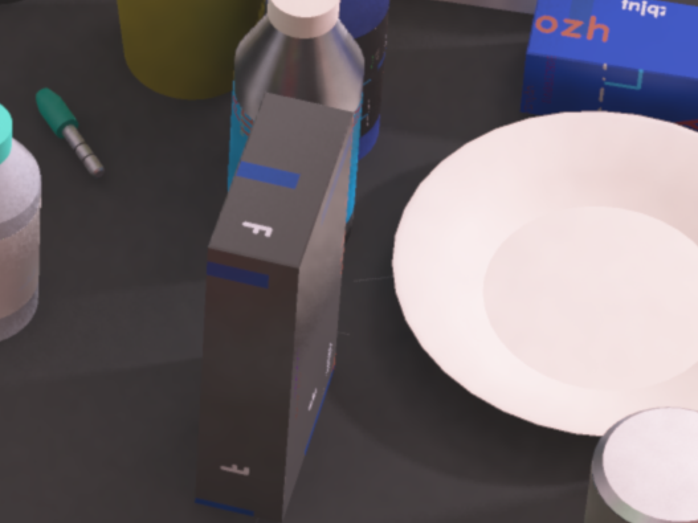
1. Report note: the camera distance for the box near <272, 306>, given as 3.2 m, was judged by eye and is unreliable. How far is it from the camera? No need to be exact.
2.4 m
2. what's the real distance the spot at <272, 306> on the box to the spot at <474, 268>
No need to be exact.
0.2 m
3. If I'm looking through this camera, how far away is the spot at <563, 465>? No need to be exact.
2.5 m
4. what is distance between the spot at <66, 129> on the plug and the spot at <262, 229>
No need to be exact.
0.3 m
